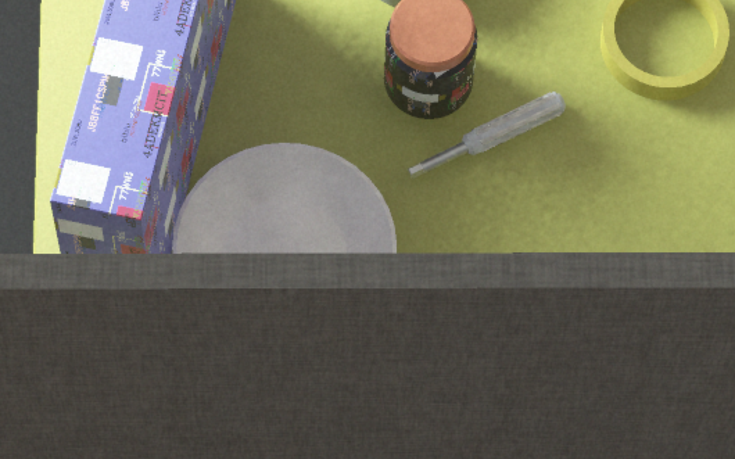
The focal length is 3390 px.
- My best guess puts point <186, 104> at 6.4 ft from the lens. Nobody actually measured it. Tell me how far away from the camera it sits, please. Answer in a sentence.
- That's 7.7 ft.
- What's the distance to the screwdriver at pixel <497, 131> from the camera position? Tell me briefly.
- 8.1 ft from the camera.
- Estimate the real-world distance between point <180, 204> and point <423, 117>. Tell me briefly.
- approx 0.6 ft
